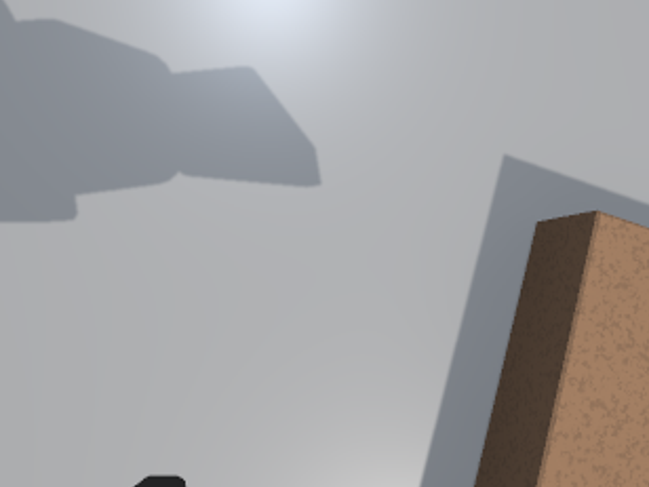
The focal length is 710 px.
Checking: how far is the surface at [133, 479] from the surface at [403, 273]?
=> 84 millimeters
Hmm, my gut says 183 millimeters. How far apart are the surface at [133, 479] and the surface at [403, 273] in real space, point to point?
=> 84 millimeters
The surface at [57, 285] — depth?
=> 184 millimeters
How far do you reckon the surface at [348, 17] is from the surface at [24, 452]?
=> 137 millimeters
